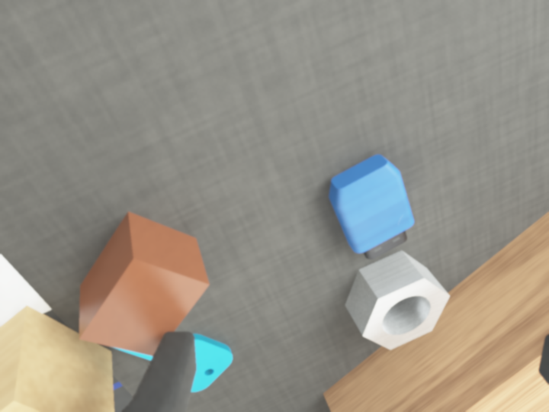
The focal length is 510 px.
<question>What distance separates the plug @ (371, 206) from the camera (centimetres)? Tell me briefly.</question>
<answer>16.7 cm from the camera.</answer>
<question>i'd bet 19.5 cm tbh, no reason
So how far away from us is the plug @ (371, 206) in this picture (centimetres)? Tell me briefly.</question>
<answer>16.7 cm from the camera.</answer>
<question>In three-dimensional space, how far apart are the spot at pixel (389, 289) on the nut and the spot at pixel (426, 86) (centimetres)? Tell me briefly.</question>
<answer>My estimate is 7.3 cm.</answer>
